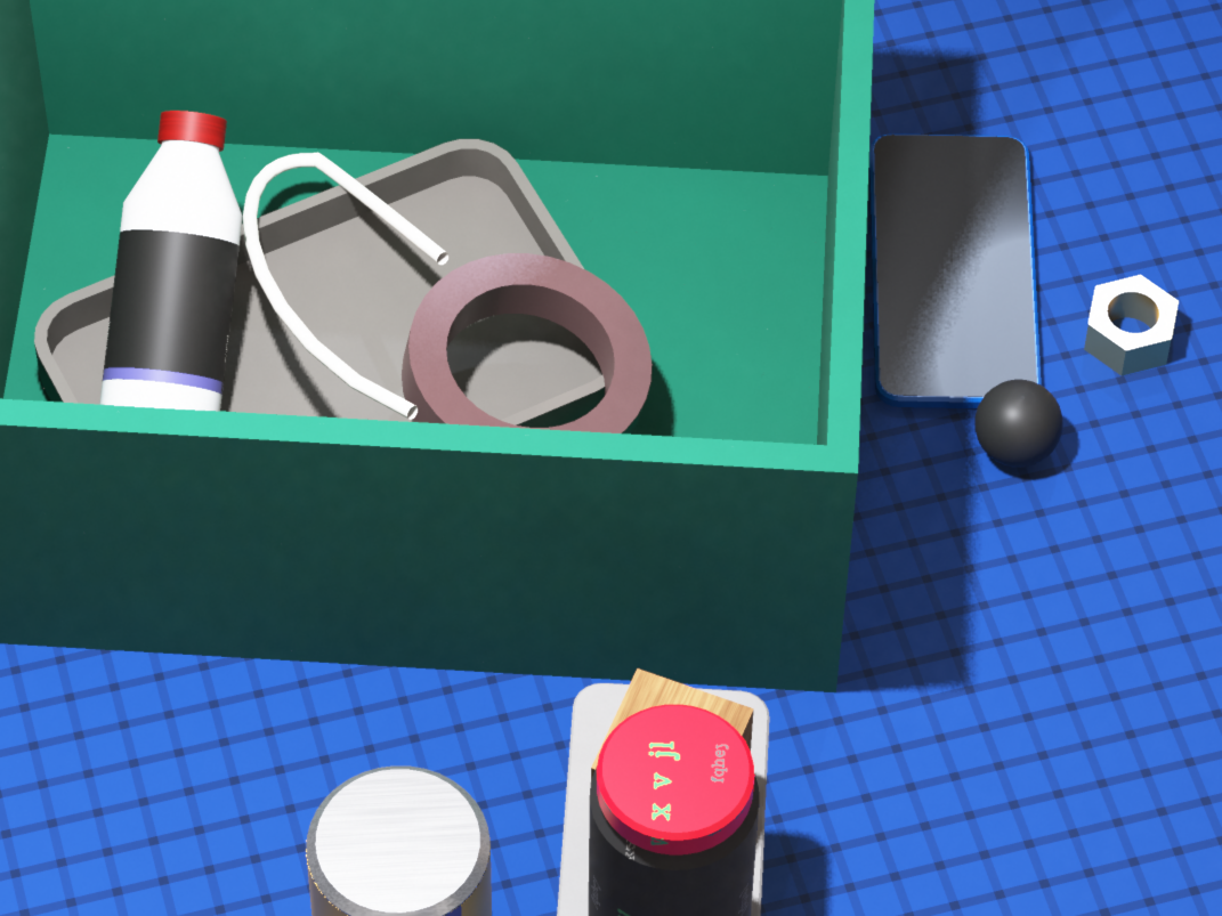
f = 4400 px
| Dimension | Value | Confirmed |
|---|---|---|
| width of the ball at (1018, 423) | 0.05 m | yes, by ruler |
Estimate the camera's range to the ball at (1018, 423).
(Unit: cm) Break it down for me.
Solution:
Real span ≈ 5.0 cm (your figure)
Opposite edges: (988, 392), (1049, 453)
Span in pixels = √((1049 − 988)² + (453 − 392)²) = 86 px
Depth = focal length × real span ÷ span in pixels = 4400 × 5.0 ÷ 86 = 255.8 cm
